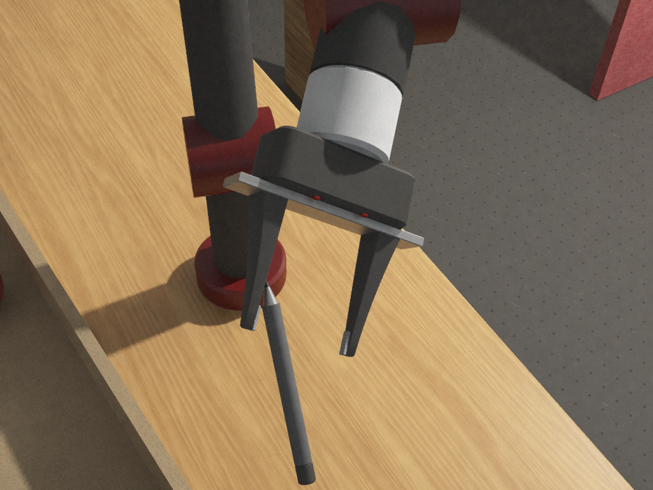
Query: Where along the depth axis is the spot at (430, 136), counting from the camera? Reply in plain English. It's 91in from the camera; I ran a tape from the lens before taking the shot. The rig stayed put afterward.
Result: In camera coordinates, the spot at (430, 136) has a depth of 91in.
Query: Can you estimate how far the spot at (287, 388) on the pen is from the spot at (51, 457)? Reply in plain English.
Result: The vector from the spot at (287, 388) on the pen to the spot at (51, 457) has a length of 19in.
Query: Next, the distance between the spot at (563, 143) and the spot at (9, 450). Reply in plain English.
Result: The 3D distance between the spot at (563, 143) and the spot at (9, 450) comes to 70in.
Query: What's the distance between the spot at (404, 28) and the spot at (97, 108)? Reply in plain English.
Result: The direct distance between the spot at (404, 28) and the spot at (97, 108) works out to 33in.
